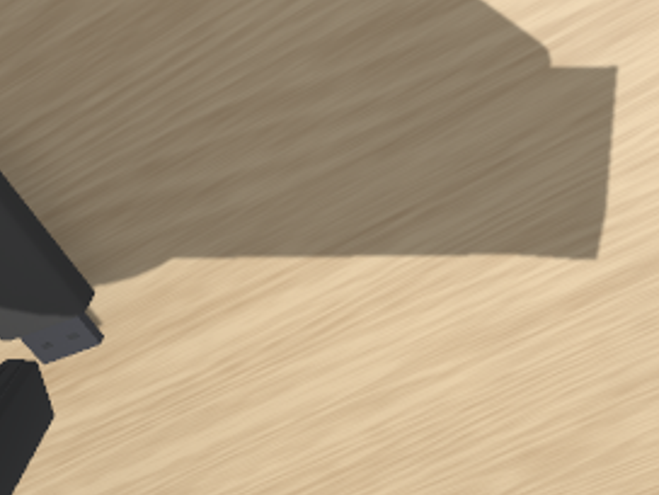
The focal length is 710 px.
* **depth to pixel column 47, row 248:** 14.6 centimeters.
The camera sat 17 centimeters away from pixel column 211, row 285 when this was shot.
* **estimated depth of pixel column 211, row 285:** 17 centimeters.
